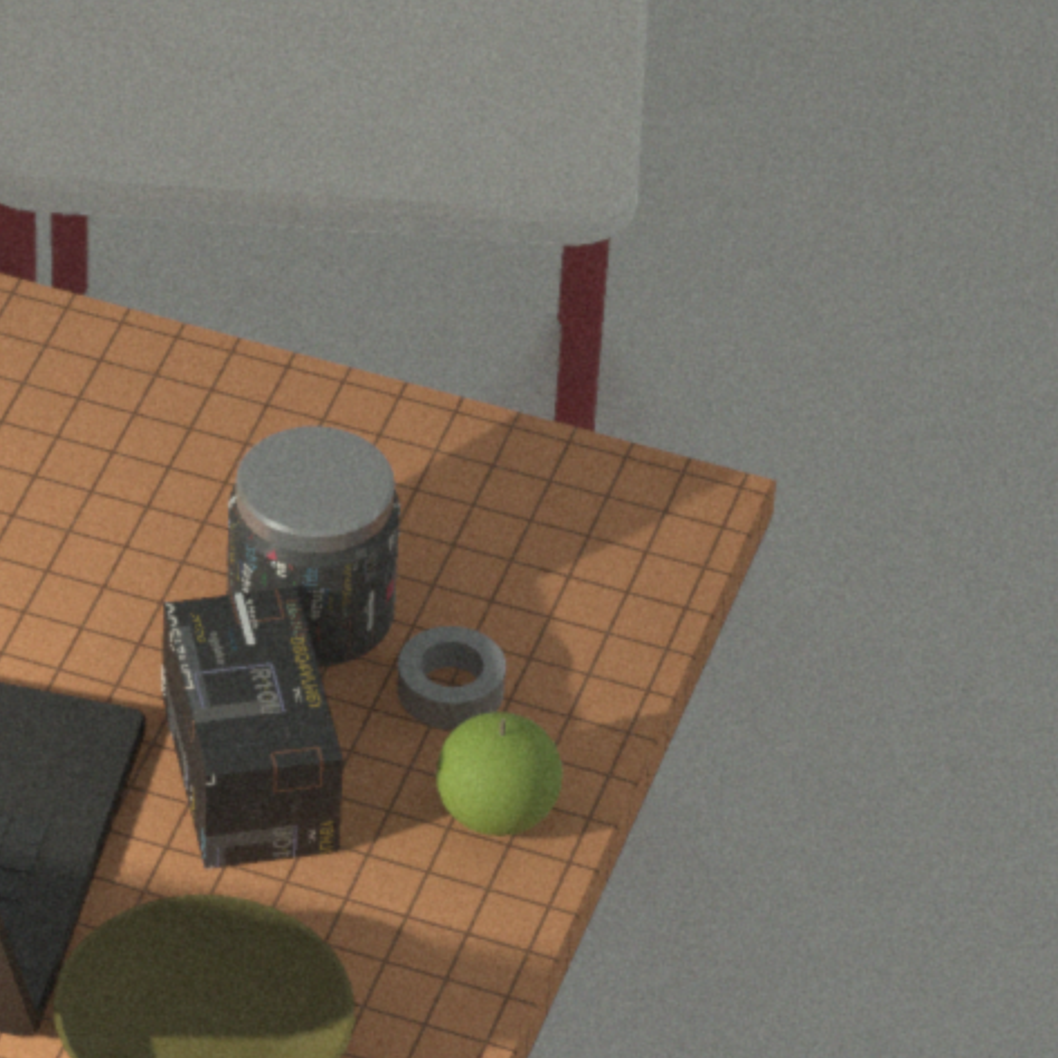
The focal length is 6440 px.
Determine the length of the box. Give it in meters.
close to 0.14 metres
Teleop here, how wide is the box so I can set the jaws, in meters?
0.08 metres, roughly.
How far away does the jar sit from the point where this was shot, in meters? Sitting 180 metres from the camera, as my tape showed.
180 metres can't be right. It looks like about 3.19 metres.
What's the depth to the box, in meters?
Looks like 3.14 metres.
